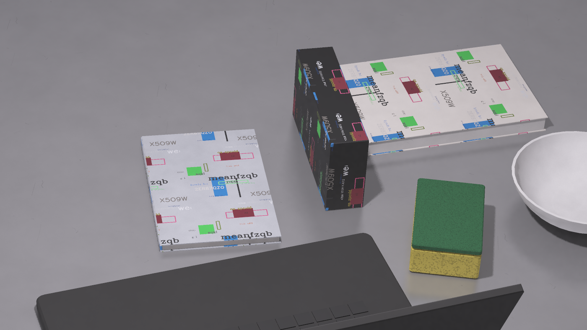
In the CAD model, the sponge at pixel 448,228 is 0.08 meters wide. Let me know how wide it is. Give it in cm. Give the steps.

Actual size = 8.0 cm (from the question)
No estimate is needed, so the answer is 8.0 cm.
